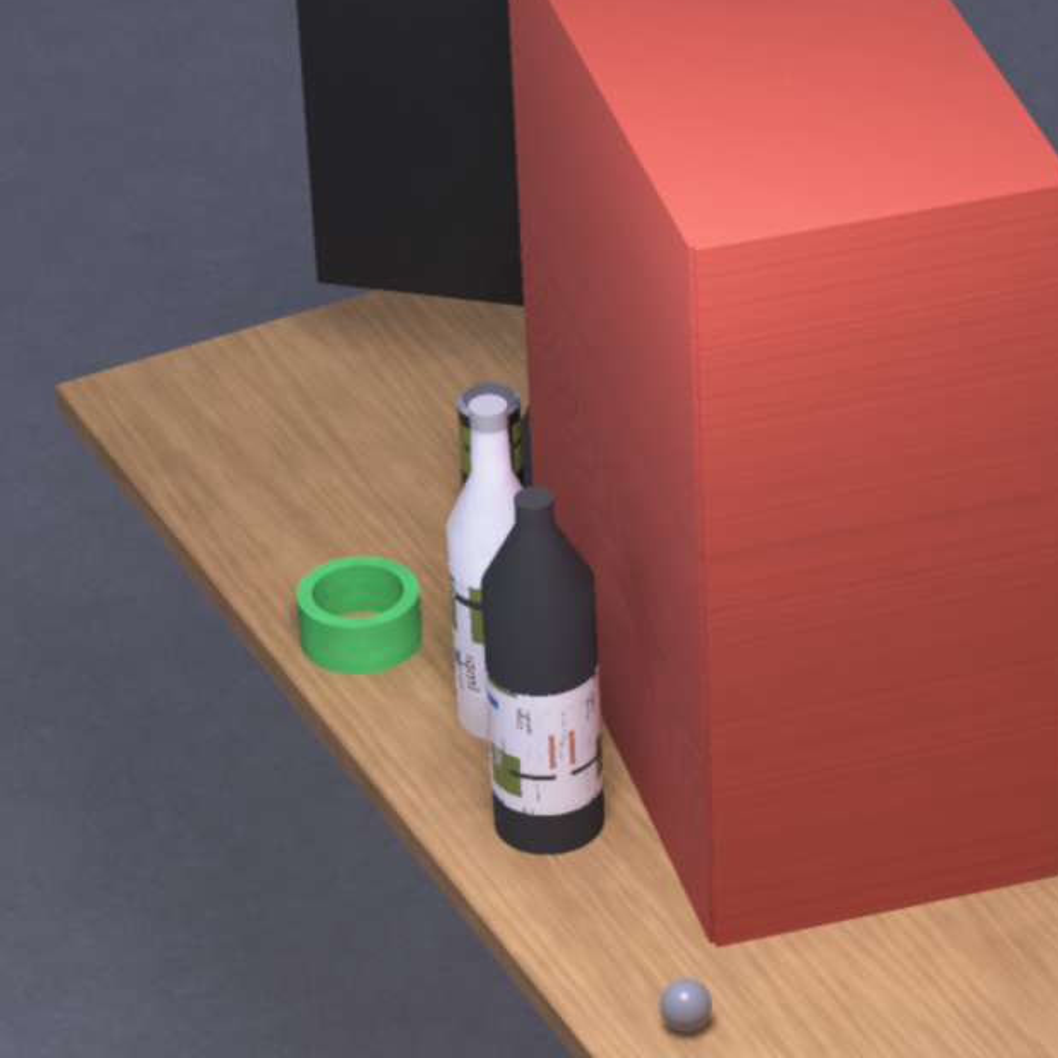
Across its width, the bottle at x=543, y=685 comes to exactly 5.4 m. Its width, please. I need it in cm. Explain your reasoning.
5.4 m can't be right, so I'll go by the picture.
Depth ≈ 425.4 cm
Edge pixels: (484, 673), (597, 668)
Span in pixels = √((597 − 484)² + (673 − 668)²) = 113 px
Focal length ≈ 5510 px
Physical span = depth × span in pixels / focal length = 425.4 × 113 / 5510 = 8.7 cm
